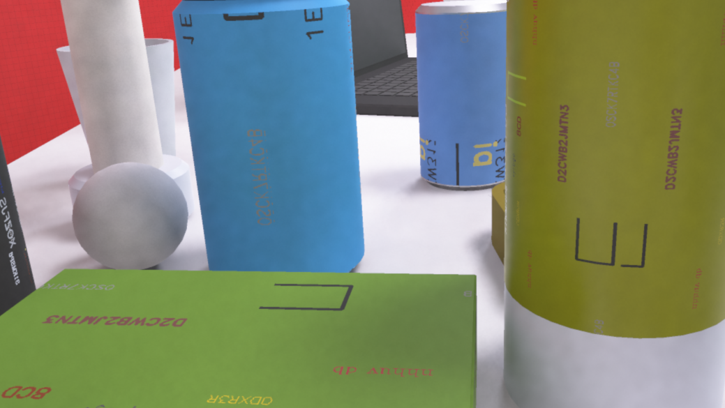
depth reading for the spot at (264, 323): 23 centimeters
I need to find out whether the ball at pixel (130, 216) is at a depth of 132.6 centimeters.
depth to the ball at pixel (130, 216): 33.7 centimeters
